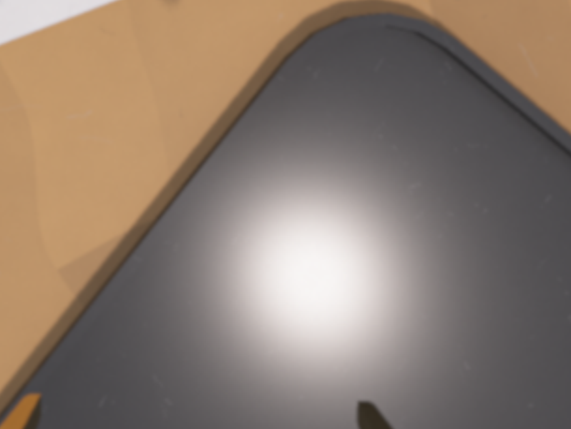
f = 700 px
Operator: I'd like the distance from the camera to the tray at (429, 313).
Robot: 28.7 cm.
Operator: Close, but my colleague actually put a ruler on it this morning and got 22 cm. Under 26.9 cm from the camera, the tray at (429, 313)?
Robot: Yes.
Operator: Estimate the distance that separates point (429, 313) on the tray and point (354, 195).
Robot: 4.3 cm.
